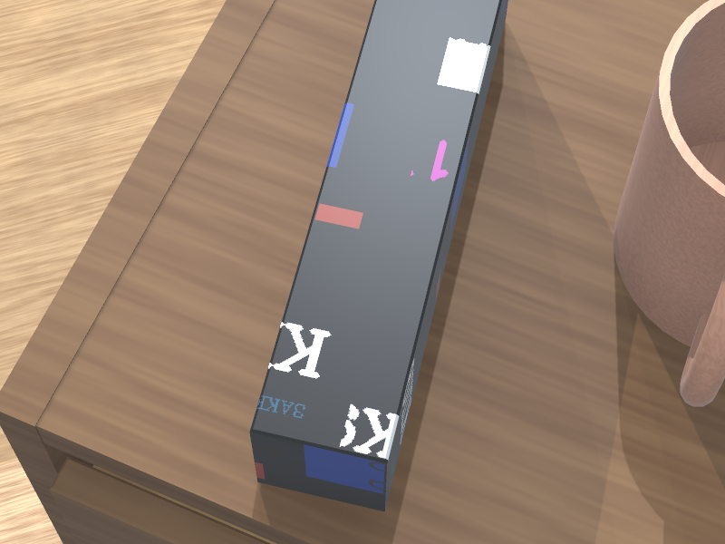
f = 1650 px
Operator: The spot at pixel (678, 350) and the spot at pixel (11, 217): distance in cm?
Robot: ~175 cm
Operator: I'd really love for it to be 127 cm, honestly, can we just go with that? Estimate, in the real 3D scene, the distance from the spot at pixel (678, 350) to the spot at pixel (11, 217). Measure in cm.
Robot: ~175 cm
